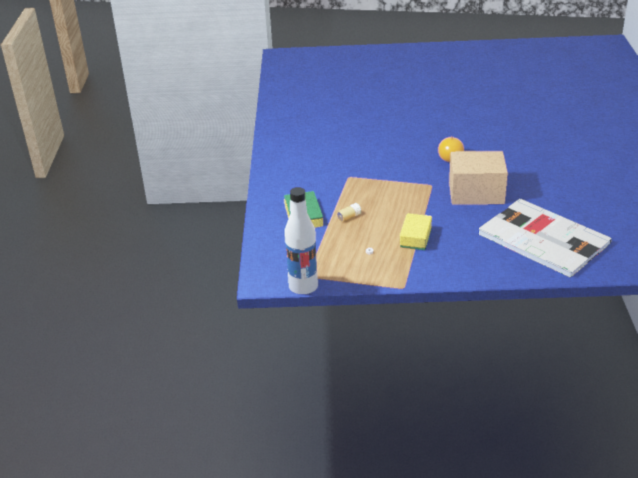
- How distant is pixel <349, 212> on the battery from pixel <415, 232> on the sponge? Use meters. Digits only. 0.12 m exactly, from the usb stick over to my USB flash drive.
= 0.17
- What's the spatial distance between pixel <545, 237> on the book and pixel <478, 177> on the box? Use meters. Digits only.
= 0.21
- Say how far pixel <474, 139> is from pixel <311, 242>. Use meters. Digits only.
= 0.73
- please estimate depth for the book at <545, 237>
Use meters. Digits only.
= 1.98
